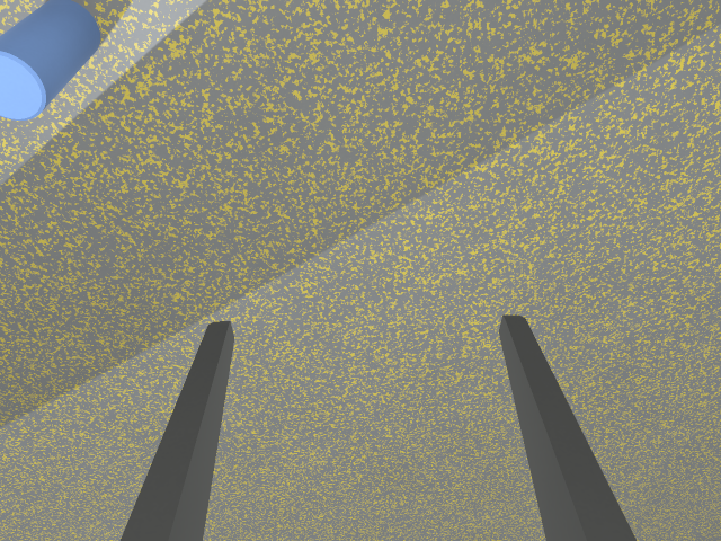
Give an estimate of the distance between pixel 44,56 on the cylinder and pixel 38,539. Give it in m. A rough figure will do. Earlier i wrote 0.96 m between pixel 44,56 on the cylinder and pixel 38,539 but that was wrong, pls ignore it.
0.44

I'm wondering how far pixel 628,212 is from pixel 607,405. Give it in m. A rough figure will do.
0.16

